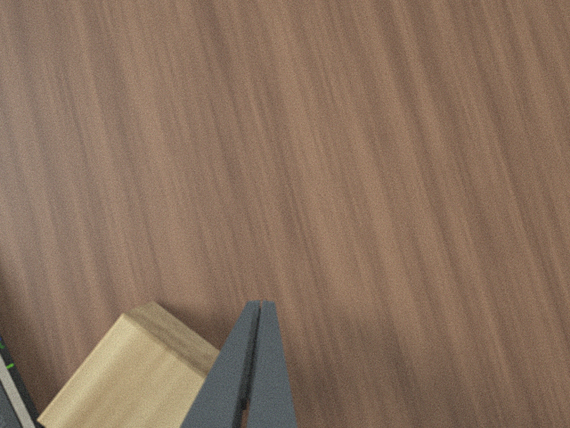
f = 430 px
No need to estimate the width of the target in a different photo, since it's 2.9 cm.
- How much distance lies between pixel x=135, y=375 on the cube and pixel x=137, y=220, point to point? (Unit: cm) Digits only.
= 5
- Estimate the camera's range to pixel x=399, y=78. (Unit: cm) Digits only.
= 14.6
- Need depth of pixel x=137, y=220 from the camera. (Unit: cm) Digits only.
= 13.7
